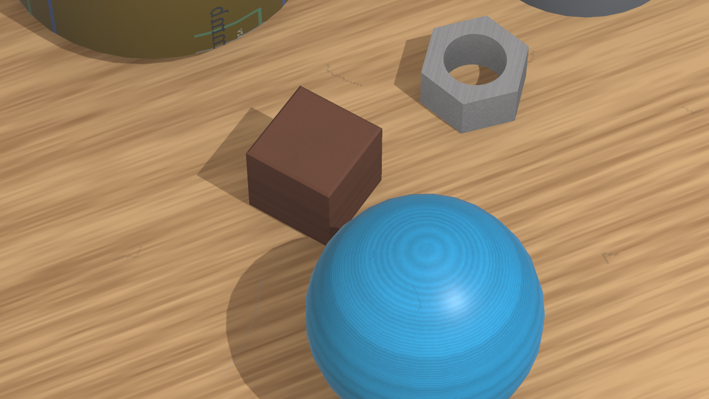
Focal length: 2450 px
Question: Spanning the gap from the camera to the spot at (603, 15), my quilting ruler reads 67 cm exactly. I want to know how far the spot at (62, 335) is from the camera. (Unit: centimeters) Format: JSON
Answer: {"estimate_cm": 61.6}

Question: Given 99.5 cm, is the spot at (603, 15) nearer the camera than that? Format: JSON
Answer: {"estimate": true}

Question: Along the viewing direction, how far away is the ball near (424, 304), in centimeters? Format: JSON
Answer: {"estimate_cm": 55.8}

